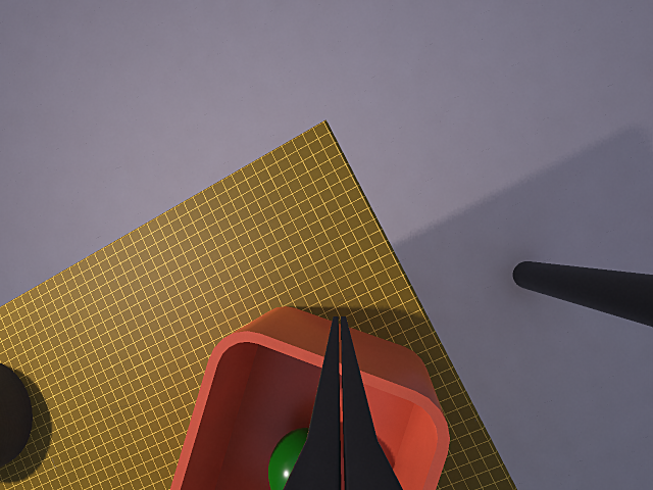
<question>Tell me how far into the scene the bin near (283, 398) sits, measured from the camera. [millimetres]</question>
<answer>~297 millimeters</answer>
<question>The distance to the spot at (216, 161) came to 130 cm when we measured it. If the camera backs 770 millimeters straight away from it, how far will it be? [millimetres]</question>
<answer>2070 millimeters</answer>
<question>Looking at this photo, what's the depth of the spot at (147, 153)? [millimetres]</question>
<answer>~1347 millimeters</answer>
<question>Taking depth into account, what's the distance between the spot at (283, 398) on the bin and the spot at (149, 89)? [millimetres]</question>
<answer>~1455 millimeters</answer>
